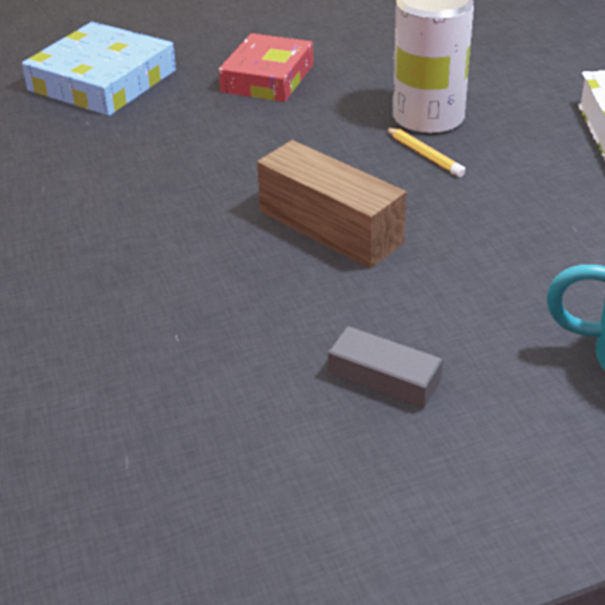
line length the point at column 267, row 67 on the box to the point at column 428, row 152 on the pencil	20cm
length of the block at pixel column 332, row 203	13cm
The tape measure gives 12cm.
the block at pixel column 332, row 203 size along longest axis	12cm
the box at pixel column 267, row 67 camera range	91cm
